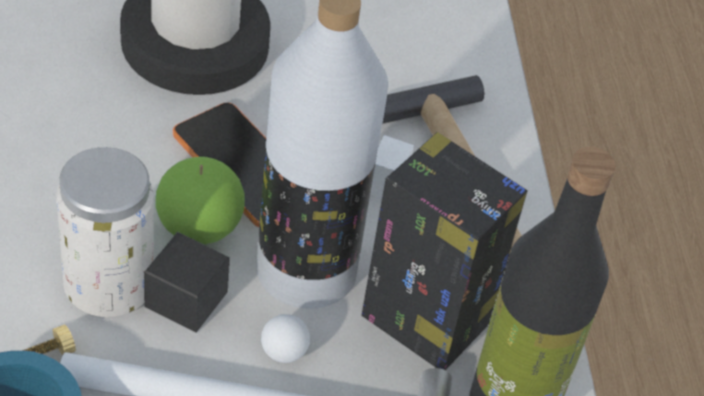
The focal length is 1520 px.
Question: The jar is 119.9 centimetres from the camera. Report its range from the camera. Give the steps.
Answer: Depth ≈ 119.9 cm (as stated)
No estimate is needed, so the answer is 119.9 cm.
